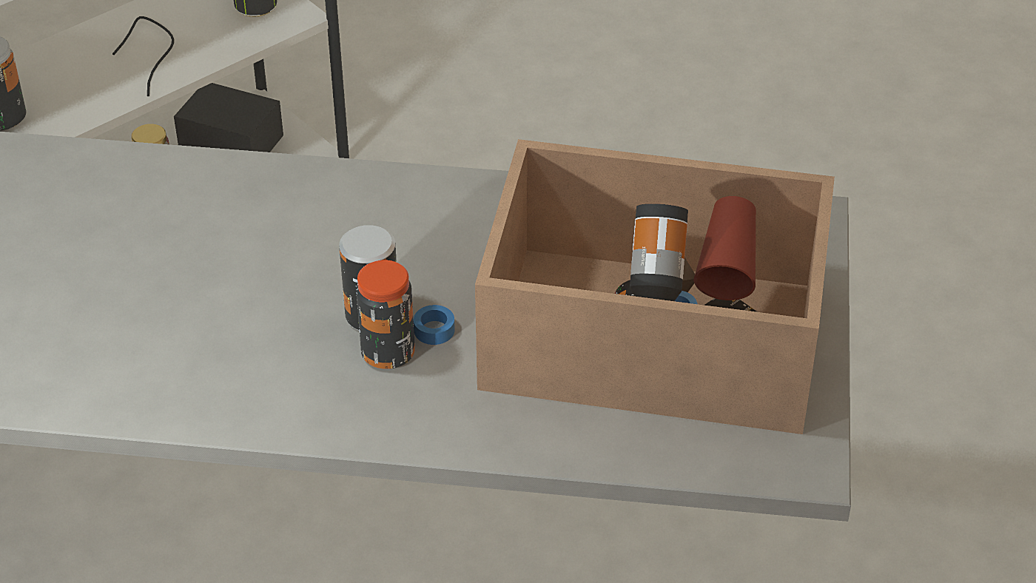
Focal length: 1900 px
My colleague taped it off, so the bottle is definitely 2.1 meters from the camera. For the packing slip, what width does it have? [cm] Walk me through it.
Distance from the camera = 210.0 cm (given)
Edges: (632, 249), (684, 254)
Apparent size = √((684 - 632)² + (254 - 249)²) = 52 px
Physical size = distance from the camera × apparent size / focal length = 210.0 × 52 / 1900 = 5.7 cm
